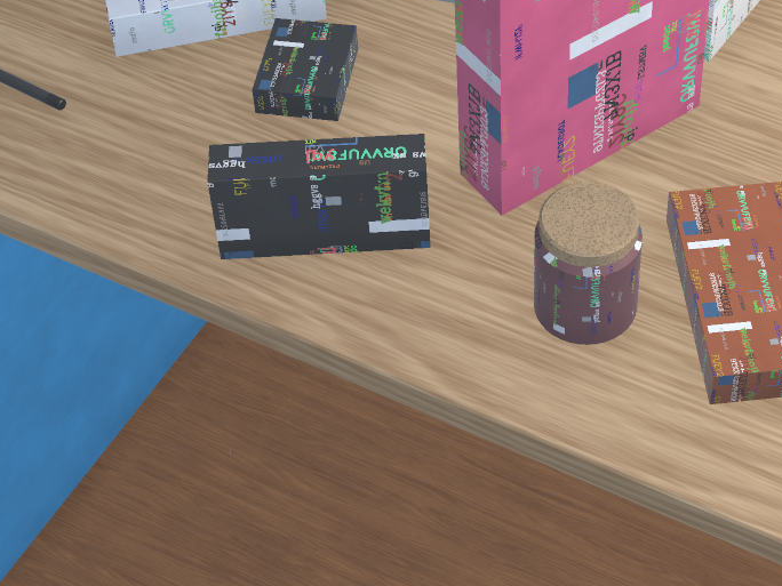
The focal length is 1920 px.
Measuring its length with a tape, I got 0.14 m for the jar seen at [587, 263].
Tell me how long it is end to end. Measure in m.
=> 0.14
